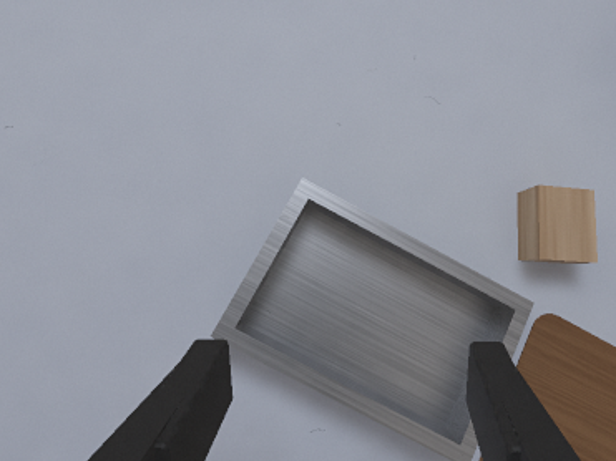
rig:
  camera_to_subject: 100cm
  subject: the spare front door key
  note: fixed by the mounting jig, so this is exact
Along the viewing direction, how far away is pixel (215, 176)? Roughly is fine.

Approximately 23cm.

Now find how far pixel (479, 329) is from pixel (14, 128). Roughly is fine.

It's about 25cm.

